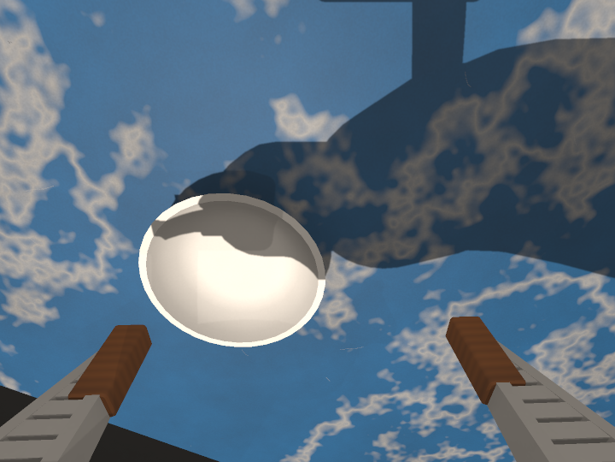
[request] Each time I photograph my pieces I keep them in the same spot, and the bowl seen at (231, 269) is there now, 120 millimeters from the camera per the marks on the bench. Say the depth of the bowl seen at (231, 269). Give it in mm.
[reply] 120 millimeters.
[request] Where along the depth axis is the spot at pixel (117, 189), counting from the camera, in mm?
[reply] 109 millimeters.
